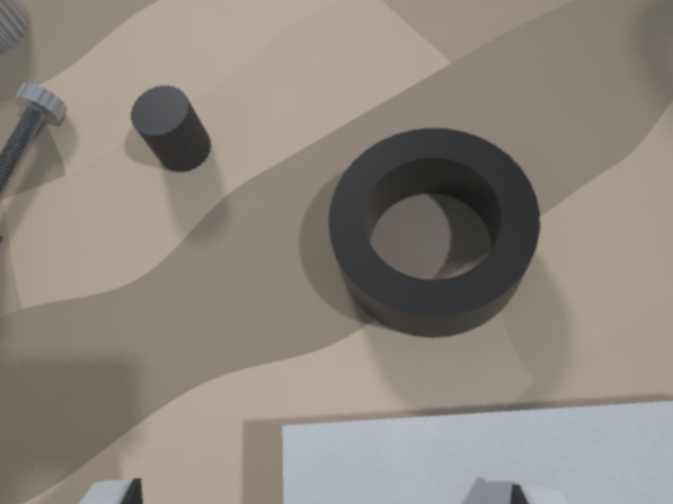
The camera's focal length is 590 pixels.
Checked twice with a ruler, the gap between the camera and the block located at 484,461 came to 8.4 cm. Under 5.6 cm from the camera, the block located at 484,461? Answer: no
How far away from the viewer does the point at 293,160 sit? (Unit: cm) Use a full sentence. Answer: Measured from the camera, the point at 293,160 is 13.2 cm away.
